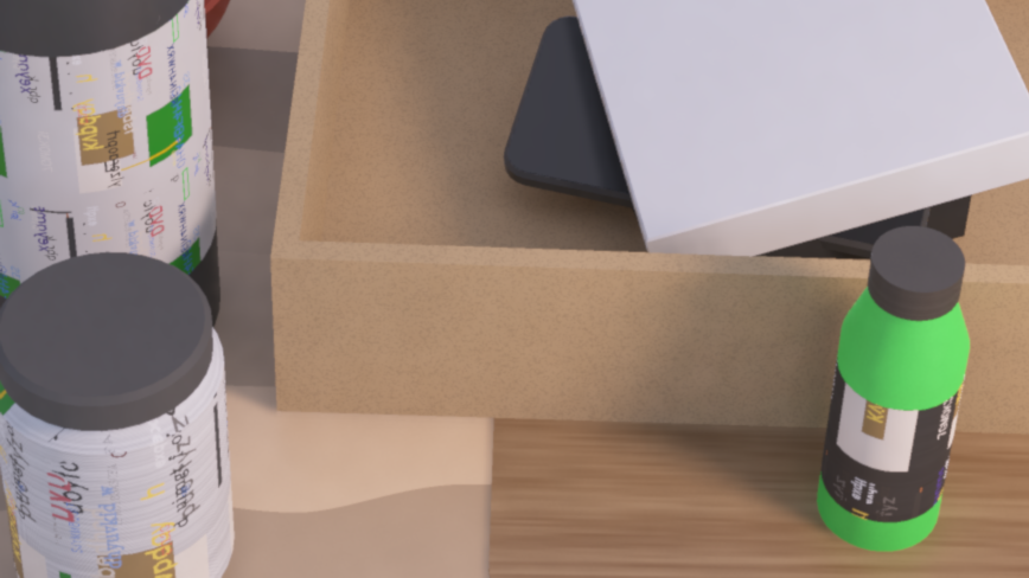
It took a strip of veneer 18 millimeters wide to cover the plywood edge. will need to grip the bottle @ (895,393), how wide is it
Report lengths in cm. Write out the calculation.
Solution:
Distance: about 91.4 cm
Edges: (834, 378), (959, 399)
Span in pixels = sqrt((959 - 834)^2 + (399 - 378)^2) = 127 px
Focal length: about 2810 px
Real span = distance * span in pixels / focal length = 91.4 * 127 / 2810 = 4.1 cm
